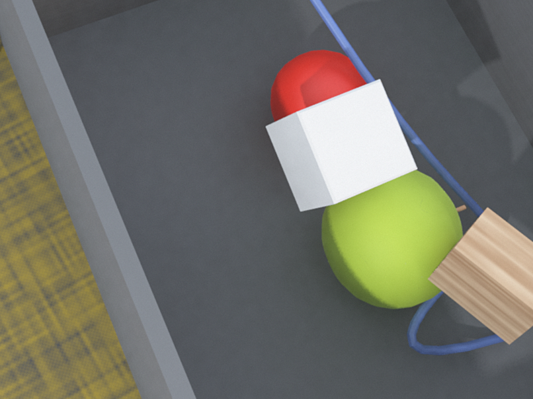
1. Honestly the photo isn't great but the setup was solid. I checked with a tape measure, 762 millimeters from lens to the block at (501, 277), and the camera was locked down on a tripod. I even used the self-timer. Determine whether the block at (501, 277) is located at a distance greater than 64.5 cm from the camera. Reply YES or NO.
YES
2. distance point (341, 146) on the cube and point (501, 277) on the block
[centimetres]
14.2 cm
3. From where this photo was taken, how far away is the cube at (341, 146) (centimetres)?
Depth: 77.9 cm.
